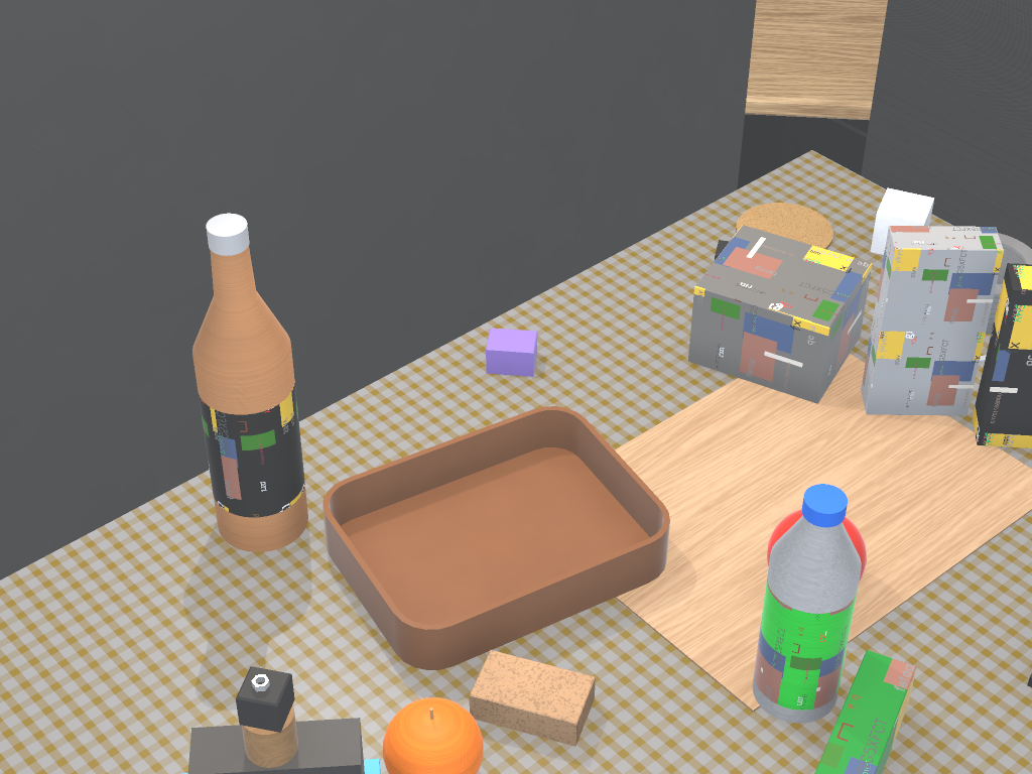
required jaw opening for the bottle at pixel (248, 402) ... 0.07 metres.
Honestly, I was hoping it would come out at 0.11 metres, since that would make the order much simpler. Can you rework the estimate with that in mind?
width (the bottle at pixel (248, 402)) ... 0.07 metres.
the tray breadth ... 0.25 metres.
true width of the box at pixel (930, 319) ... 0.1 metres.
